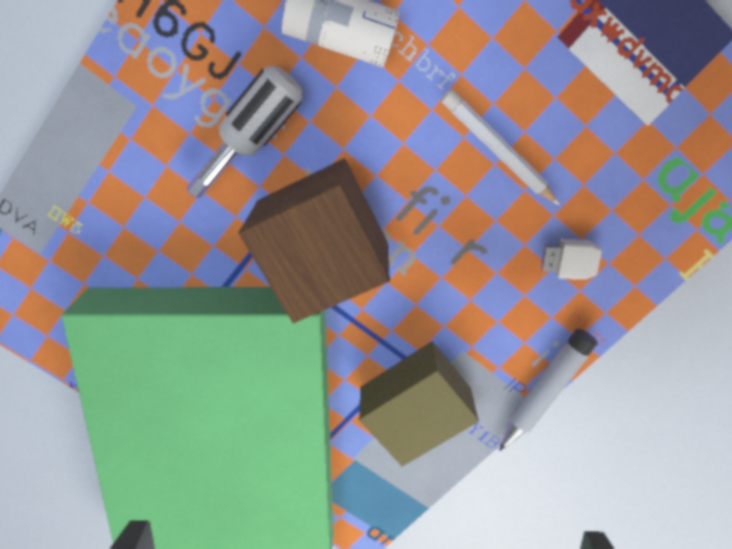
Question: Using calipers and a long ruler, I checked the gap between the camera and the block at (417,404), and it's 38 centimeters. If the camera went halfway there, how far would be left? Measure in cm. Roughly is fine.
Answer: 19 centimeters

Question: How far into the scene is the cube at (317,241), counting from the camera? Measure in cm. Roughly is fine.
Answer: 32 centimeters

